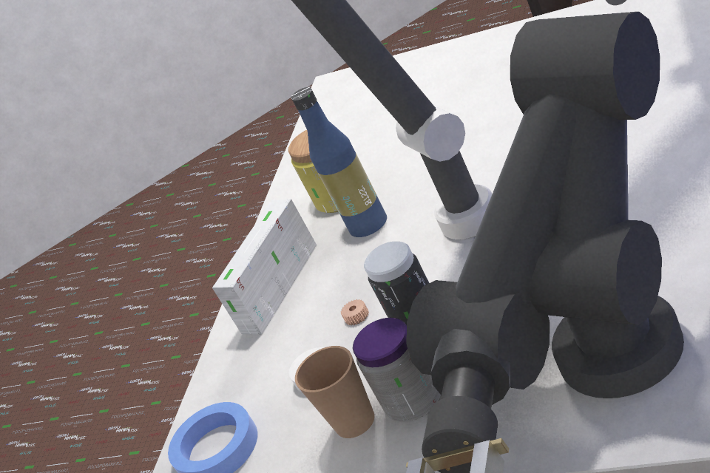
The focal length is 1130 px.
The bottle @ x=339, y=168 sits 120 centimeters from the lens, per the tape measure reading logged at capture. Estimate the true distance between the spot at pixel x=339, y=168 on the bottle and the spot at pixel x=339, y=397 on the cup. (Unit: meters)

Around 0.309 meters.

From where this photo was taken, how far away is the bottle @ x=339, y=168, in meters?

1.2 meters.

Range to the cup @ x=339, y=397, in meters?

Around 0.974 meters.

